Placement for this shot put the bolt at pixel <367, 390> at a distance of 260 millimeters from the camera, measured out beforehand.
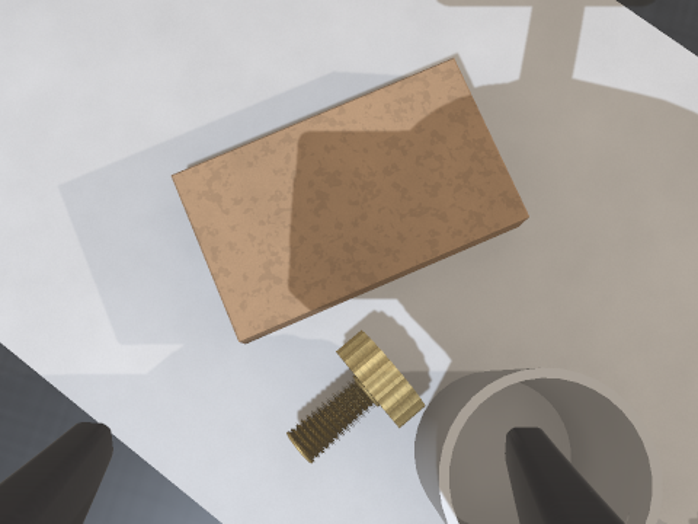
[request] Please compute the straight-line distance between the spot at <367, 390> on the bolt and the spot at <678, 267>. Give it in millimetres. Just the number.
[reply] 126
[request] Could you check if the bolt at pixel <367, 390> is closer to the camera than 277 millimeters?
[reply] Yep.
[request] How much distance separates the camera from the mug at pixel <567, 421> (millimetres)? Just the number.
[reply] 270
